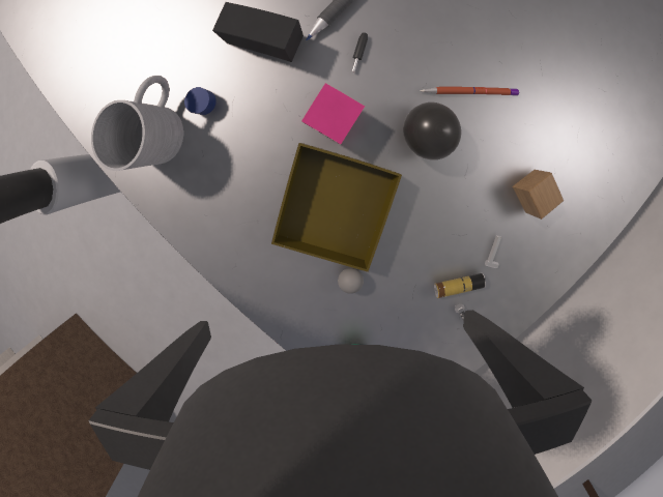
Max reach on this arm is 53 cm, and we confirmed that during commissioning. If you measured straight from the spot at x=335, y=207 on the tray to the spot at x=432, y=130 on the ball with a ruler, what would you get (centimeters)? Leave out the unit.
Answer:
15.1
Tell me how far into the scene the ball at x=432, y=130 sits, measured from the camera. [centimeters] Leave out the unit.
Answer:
31.5
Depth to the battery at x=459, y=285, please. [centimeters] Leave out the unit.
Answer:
41.6
